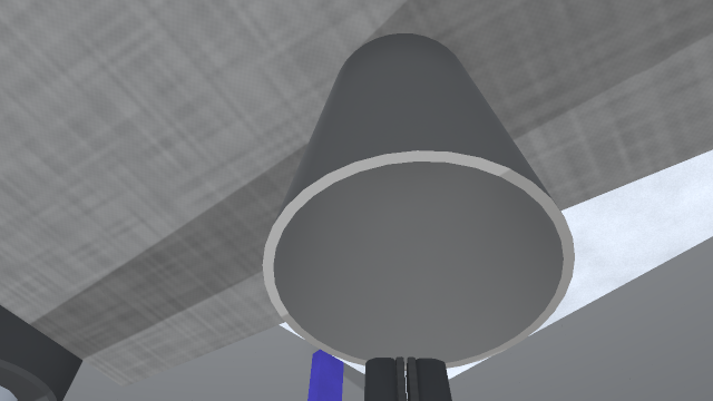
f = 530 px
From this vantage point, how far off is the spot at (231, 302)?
325 mm
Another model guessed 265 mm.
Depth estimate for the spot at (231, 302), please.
325 mm
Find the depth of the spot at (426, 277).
201 mm
